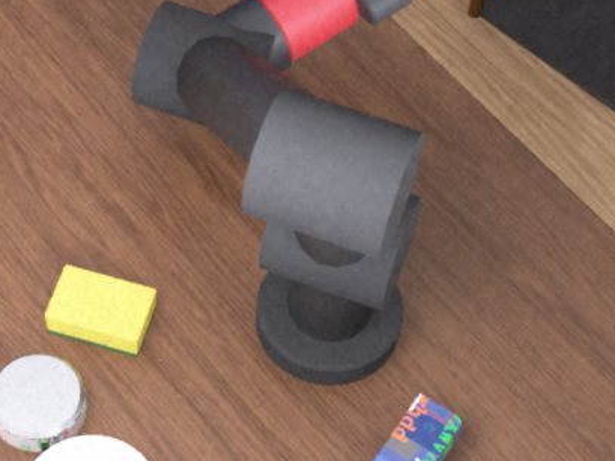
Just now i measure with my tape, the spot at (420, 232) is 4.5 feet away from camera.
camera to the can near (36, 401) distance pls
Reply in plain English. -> 4.1 feet from the camera.
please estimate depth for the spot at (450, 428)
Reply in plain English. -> The depth is 4.1 feet.
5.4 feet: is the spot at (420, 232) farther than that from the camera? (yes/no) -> no
